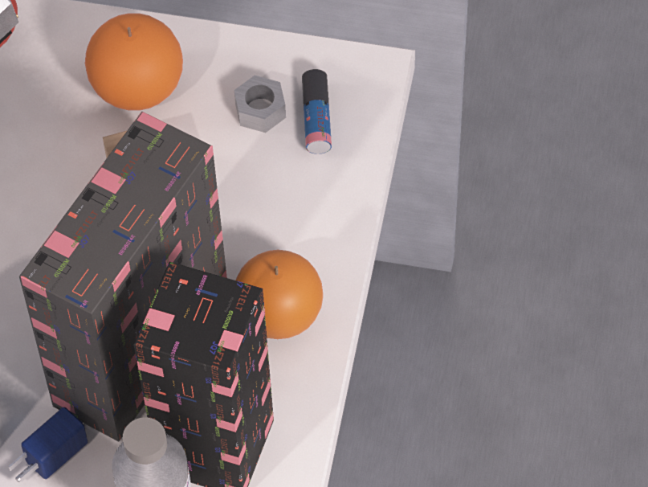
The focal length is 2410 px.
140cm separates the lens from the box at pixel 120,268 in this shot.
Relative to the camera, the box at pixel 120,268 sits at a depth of 140cm.
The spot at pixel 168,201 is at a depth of 142cm.
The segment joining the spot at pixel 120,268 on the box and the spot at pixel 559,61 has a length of 117cm.
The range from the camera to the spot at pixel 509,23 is 252cm.
